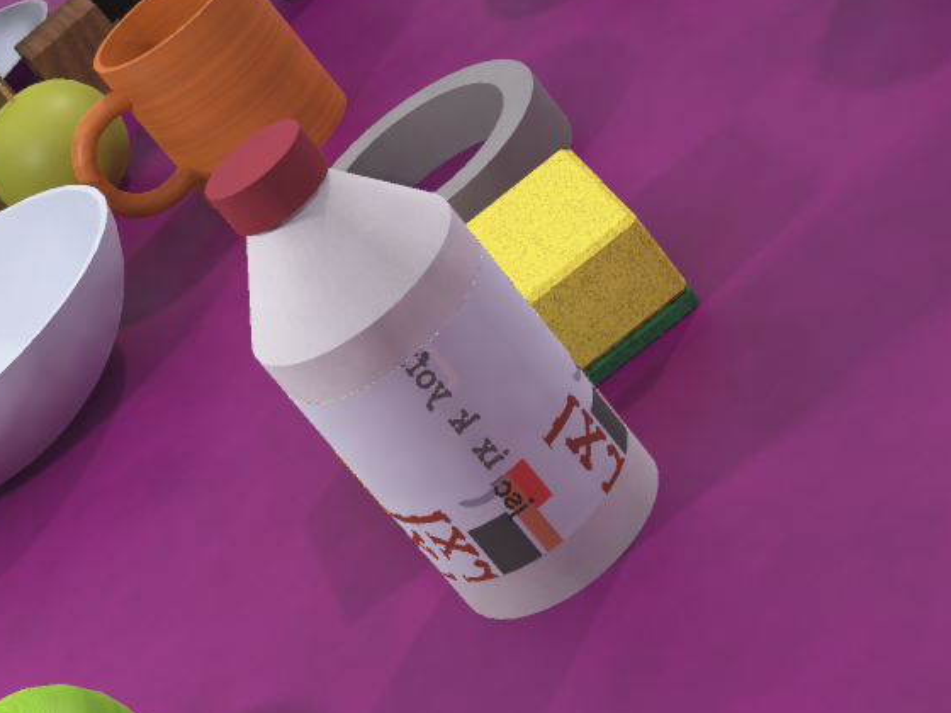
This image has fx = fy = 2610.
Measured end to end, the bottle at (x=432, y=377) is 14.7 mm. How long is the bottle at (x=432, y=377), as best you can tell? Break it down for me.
14.7 mm can't be right, so I'll go by the picture.
Distance from the camera ~ 67.7 cm
Opposite edges: (237, 146), (600, 572)
Span in the image = sqrt((600 - 237)**2 + (572 - 146)**2) = 560 px
Actual span = distance from the camera * span in the image / focal length = 67.7 * 560 / 2610 = 14.5 cm
